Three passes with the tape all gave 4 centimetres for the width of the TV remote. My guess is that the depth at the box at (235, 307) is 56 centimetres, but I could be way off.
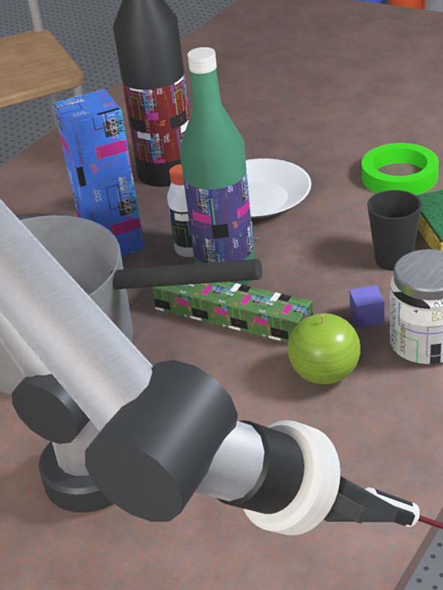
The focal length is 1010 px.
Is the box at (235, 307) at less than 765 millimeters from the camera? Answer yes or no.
No
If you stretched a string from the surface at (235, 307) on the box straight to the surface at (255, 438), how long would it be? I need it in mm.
485 millimeters
